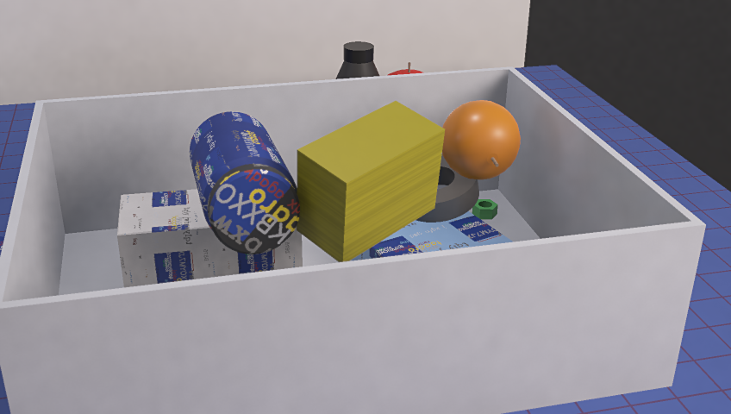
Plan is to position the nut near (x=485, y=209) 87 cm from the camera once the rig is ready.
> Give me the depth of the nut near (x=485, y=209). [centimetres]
77.4 cm
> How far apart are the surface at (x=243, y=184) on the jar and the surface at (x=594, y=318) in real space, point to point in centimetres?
22.7 cm
